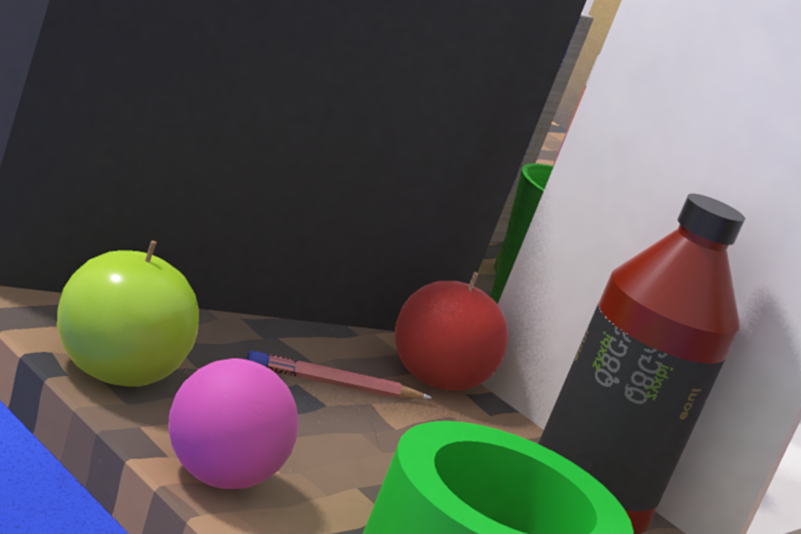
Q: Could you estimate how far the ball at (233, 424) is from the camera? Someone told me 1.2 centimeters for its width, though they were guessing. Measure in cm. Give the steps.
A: Actual size ≈ 5.5 cm
Endpoints: (187, 470), (279, 378)
Apparent size = sqrt((279 - 187)^2 + (470 - 378)^2) = 130 px
Focal length ≈ 1630 px
Distance from the camera = focal length * actual size / apparent size = 1630 * 5.5 / 130 = 69.0 cm
